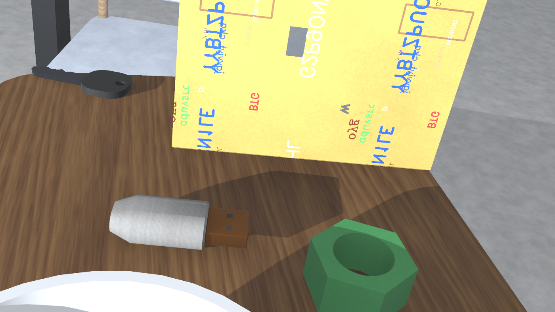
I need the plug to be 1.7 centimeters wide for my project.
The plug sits 16.8 centimeters from the camera.
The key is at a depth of 24.4 centimeters.
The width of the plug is 1.4 centimeters.
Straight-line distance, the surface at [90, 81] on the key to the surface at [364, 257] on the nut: 13.6 centimeters.
